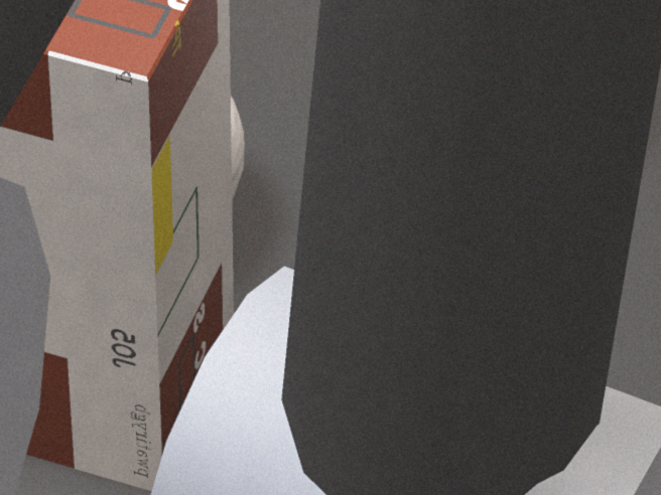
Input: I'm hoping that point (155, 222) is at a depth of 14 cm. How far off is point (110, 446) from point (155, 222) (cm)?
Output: 10.2
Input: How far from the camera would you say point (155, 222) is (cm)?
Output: 104.2
